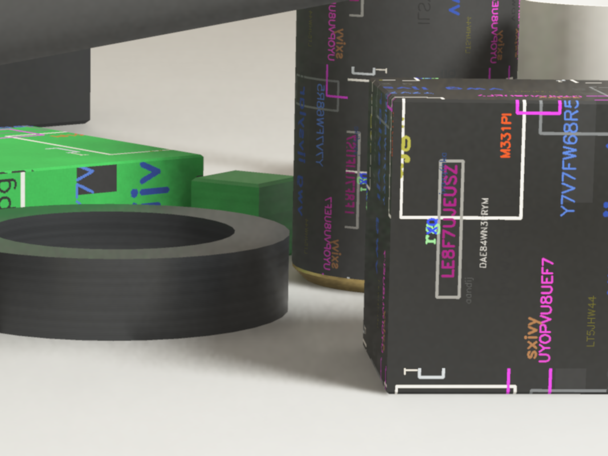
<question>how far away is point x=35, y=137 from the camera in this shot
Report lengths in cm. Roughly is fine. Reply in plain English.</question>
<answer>Its depth is about 88 cm.</answer>
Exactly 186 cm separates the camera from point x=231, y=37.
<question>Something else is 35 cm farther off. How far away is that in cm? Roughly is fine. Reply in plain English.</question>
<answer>That comes to 221 cm.</answer>
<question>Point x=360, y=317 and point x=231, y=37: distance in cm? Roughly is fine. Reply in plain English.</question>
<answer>It comes to 115 cm.</answer>
